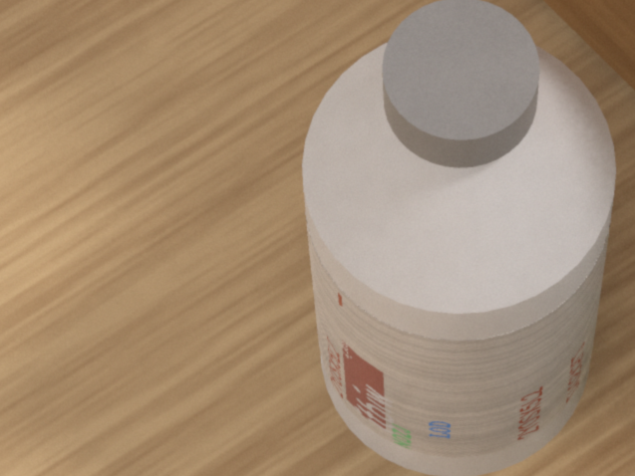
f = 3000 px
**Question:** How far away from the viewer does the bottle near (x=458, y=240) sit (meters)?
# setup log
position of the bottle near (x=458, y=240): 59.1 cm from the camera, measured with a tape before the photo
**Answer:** It's 0.591 m, as stated.

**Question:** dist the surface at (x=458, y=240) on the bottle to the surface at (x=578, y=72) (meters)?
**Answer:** 0.158 m

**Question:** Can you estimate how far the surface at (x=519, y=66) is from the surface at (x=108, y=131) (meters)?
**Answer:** 0.189 m

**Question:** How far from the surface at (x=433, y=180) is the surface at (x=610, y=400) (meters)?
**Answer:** I get 0.139 m.

